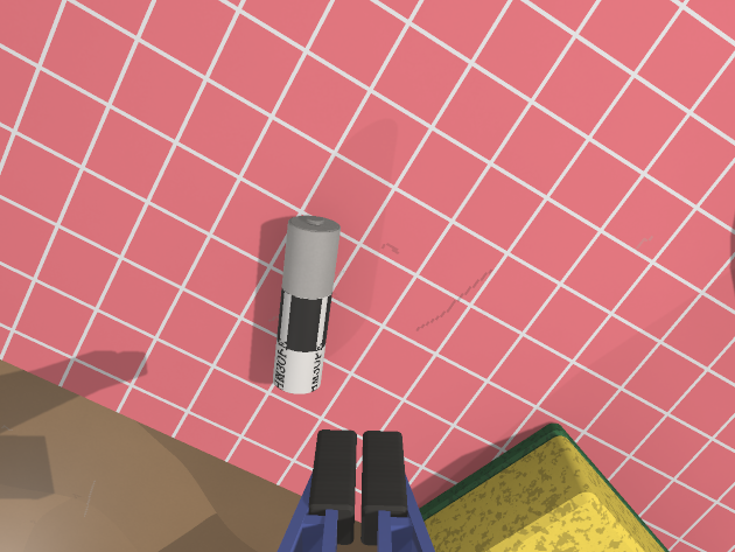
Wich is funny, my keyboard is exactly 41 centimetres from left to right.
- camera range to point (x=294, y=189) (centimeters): 17.8
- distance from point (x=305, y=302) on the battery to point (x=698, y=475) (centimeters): 14.7
